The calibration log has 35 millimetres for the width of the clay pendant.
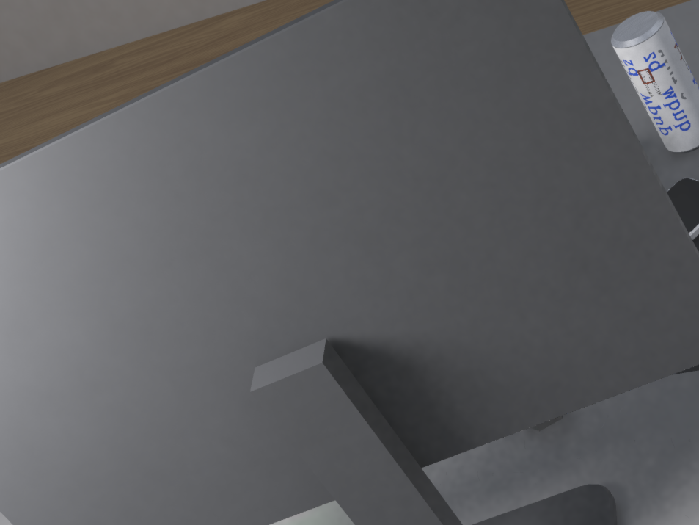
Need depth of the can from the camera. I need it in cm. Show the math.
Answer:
True span ≈ 14.0 cm
Edges: (630, 16), (696, 148)
Apparent span = √((696 − 630)² + (148 − 16)²) = 148 px
Focal length ≈ 1580 px
Depth = focal length × true span / apparent span = 1580 × 14.0 / 148 = 149.5 cm
